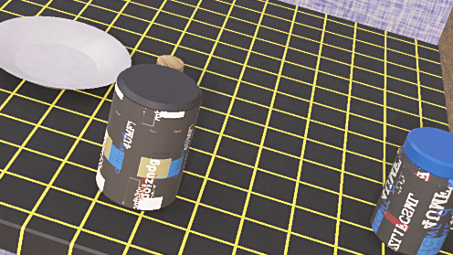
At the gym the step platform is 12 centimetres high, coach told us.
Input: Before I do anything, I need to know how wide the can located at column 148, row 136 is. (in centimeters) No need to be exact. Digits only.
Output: 7
